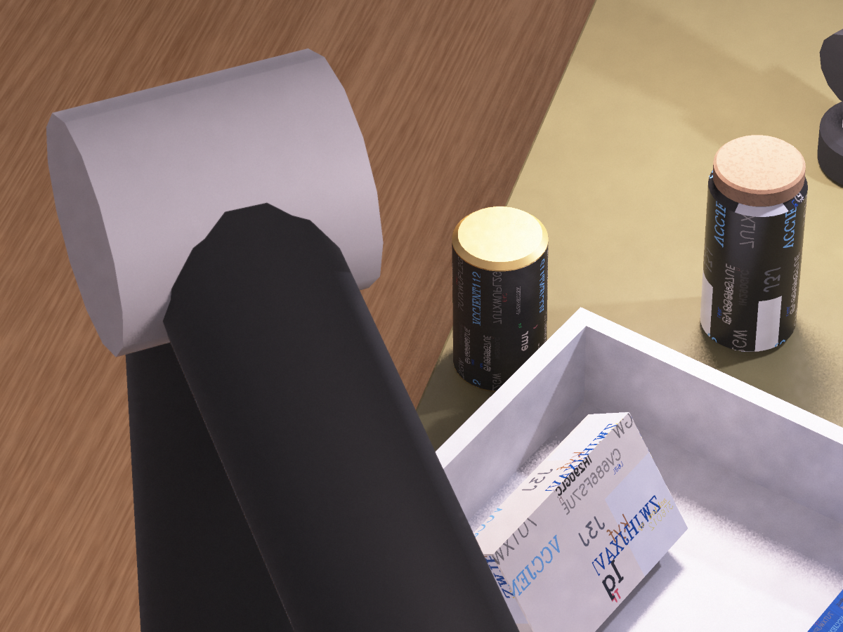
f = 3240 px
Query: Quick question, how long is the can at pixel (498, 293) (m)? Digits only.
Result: 0.13
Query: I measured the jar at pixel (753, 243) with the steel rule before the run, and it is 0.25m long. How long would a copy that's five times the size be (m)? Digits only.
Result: 1.25
